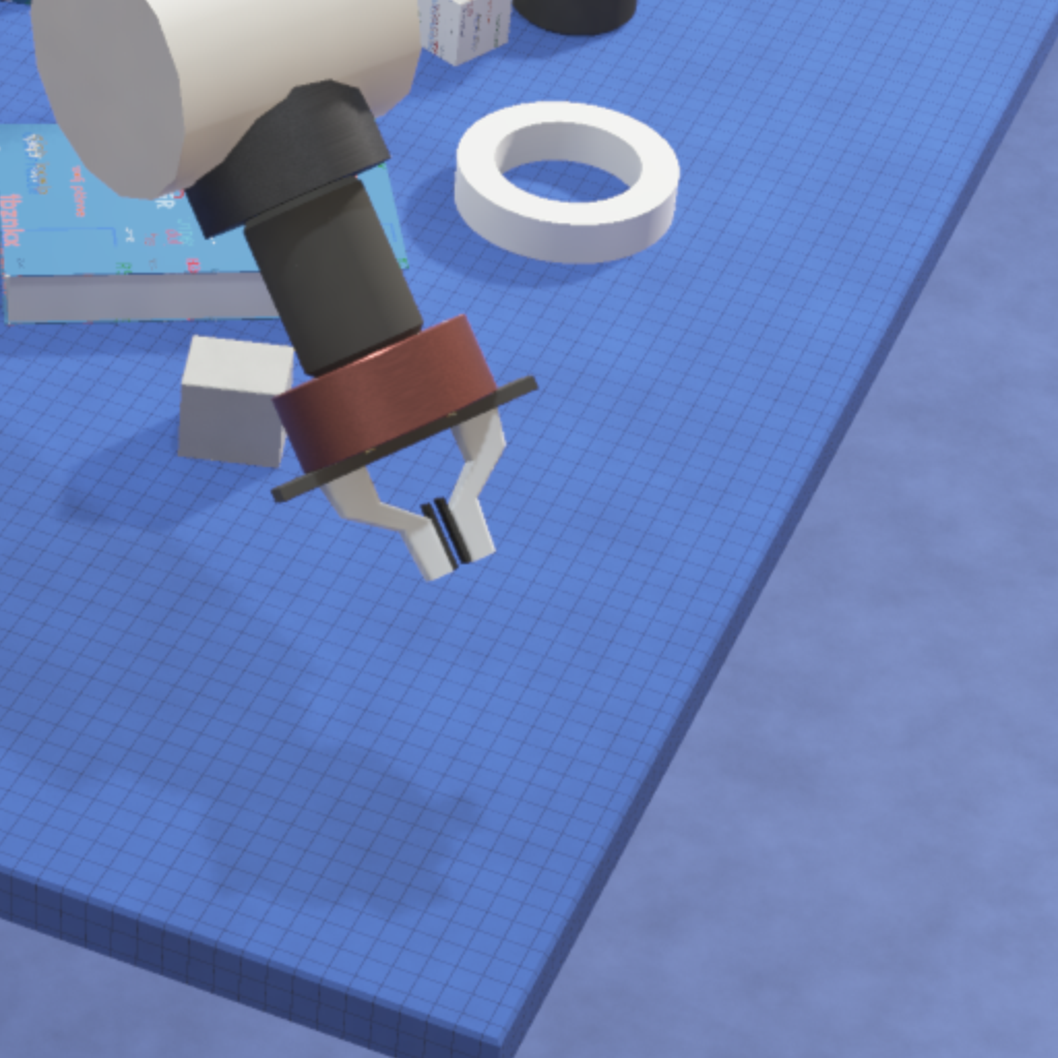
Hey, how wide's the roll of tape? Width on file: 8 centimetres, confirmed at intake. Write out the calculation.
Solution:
Physical size ≈ 8.0 cm, as given
So the width is 8.0 cm.
